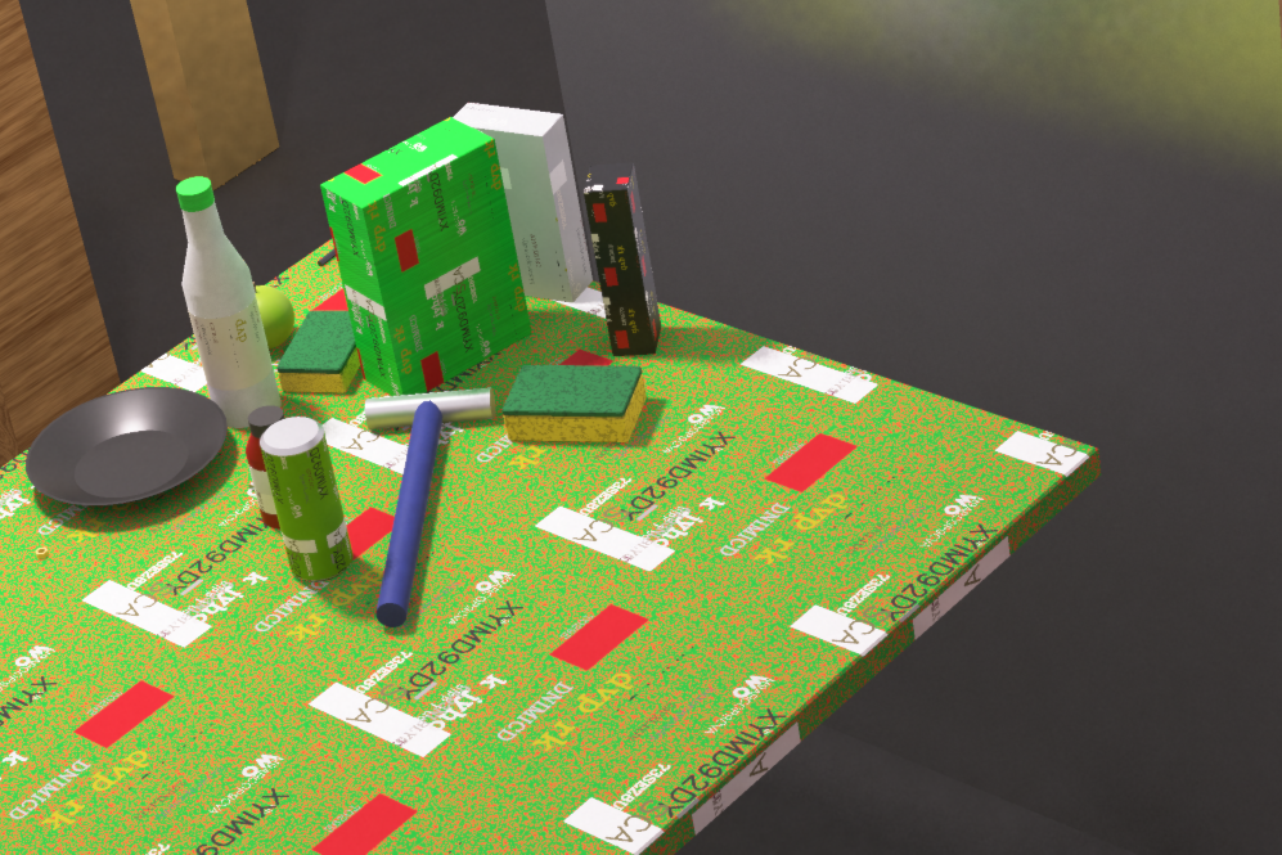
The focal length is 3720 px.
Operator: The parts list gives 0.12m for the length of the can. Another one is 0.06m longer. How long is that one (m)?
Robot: 0.18m
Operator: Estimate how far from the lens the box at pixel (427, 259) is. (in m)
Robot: 2.71m
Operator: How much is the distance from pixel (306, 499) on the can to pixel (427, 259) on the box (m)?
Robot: 0.26m
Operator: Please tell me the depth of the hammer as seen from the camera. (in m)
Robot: 2.63m
